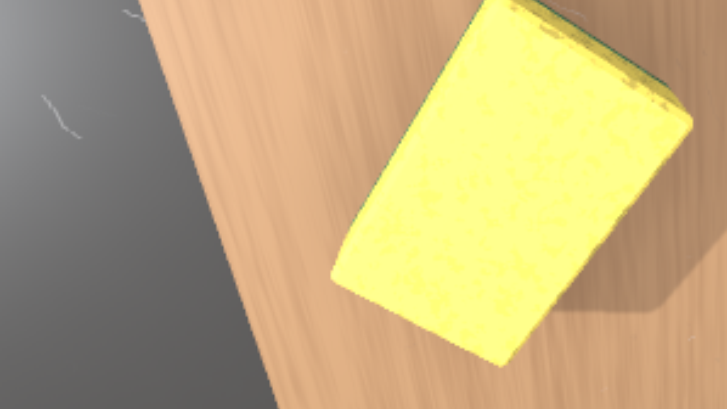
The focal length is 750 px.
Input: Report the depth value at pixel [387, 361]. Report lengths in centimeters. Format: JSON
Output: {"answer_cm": 28.8}
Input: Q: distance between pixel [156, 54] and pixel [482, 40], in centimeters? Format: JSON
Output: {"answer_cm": 11.1}
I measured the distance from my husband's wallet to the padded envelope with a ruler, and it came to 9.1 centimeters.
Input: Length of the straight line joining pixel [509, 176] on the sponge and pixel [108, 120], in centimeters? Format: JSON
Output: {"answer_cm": 13.7}
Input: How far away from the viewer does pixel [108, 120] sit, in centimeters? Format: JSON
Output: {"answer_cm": 26.5}
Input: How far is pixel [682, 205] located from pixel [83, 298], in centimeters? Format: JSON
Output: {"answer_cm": 22.1}
